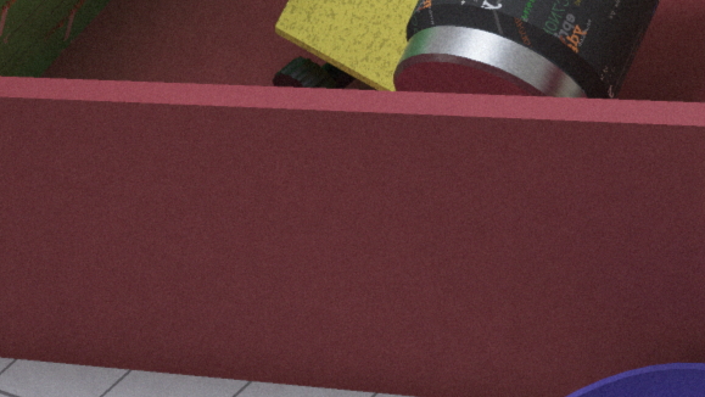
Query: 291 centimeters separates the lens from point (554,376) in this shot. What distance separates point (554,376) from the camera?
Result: 291 centimeters.
